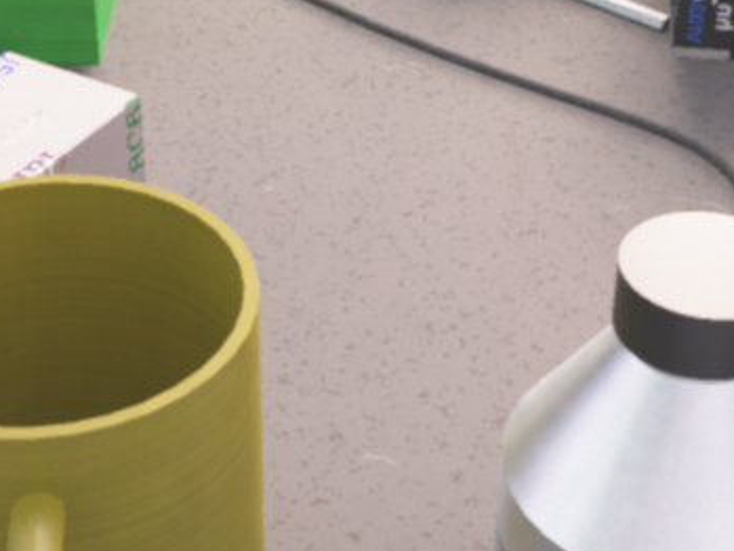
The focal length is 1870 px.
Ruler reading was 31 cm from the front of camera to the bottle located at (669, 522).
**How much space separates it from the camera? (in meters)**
0.31

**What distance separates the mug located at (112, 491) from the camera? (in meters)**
0.356

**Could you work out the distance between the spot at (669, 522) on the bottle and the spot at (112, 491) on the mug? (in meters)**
0.109

